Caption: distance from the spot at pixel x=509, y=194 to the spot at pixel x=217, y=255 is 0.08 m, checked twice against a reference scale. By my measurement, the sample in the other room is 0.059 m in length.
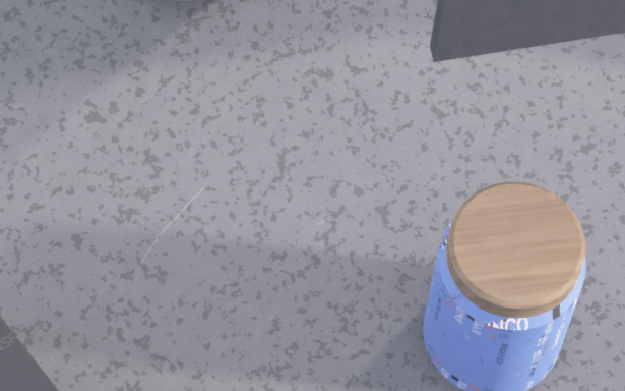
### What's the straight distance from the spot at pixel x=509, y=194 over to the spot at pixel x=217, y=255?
0.08 m

